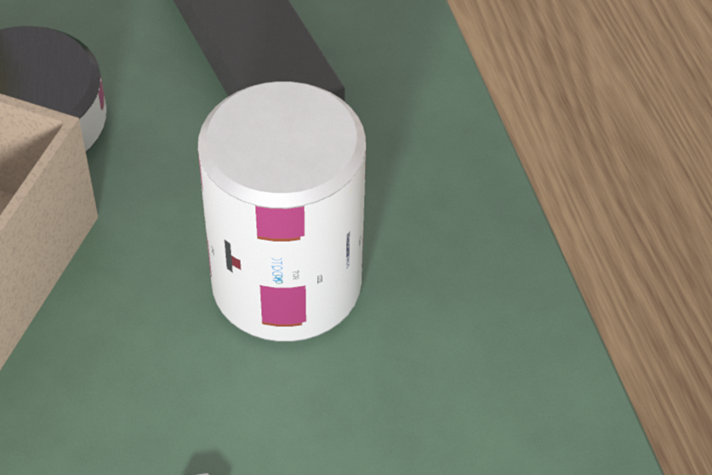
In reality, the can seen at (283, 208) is 0.07 metres wide.
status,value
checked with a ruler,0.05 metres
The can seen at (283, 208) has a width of 0.05 metres.
